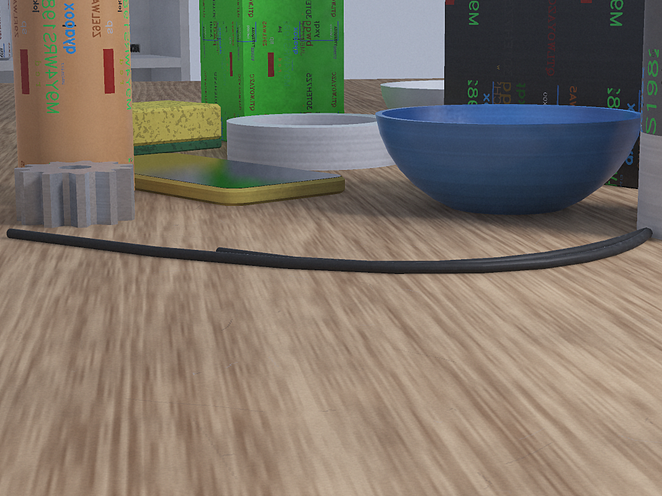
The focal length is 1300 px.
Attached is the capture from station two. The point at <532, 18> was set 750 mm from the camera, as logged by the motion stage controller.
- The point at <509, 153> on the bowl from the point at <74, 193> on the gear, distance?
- 195 mm
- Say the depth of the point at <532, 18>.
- 750 mm
